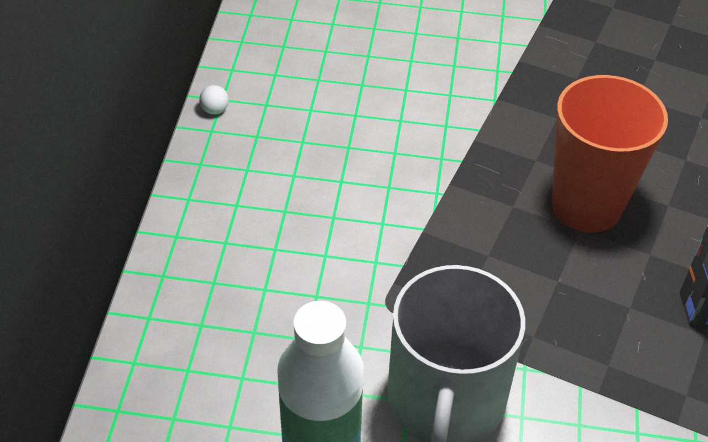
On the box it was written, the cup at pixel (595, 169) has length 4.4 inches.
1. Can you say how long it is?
4.4 inches
